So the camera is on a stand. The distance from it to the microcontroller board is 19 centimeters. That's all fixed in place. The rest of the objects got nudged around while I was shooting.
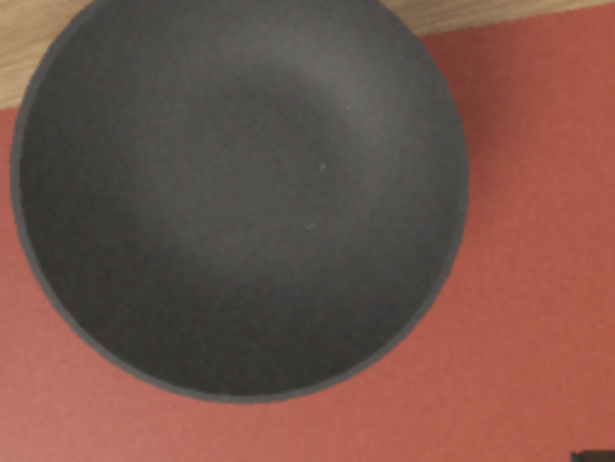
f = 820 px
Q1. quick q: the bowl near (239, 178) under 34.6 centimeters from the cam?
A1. Yes

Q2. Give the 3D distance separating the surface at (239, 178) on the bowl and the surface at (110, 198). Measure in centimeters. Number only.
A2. 4.2

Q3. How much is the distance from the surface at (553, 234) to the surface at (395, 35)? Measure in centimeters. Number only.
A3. 9.3

